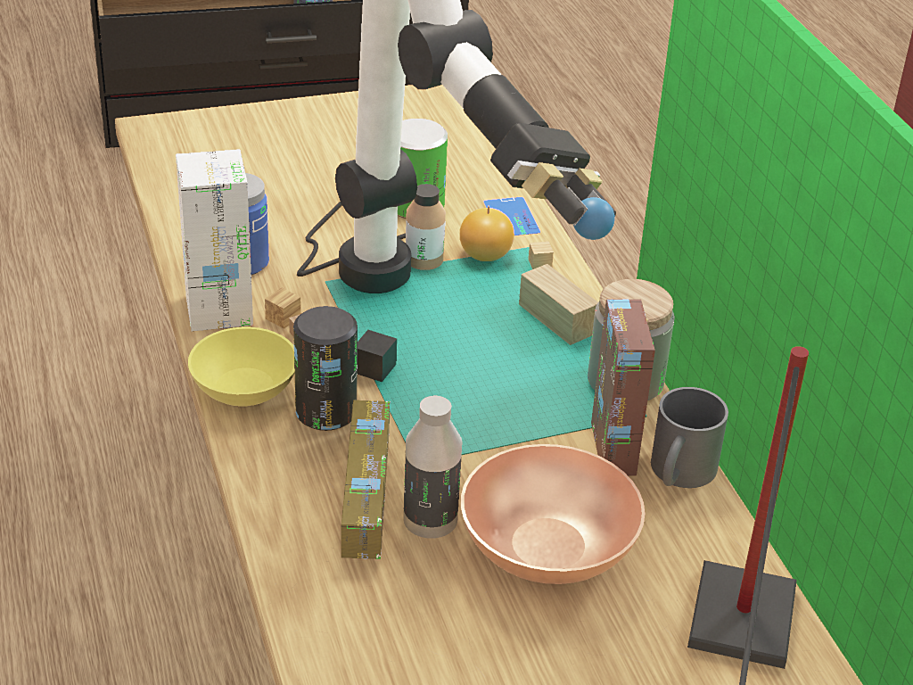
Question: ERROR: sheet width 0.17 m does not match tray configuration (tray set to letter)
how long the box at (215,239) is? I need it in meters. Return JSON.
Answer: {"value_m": 0.2}

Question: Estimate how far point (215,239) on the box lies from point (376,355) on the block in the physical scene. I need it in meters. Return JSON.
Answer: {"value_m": 0.22}

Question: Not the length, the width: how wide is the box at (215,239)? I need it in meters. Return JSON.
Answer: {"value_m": 0.07}

